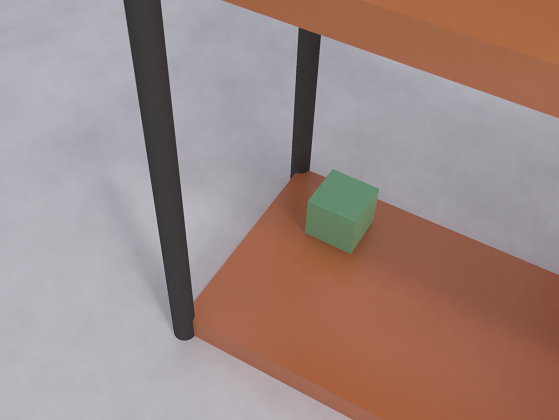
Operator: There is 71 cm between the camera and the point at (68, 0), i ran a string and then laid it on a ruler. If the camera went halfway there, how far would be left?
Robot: 35.5 cm.
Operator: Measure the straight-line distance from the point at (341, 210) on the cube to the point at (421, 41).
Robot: ~24 cm.
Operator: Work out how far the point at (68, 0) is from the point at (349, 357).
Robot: ~47.7 cm.
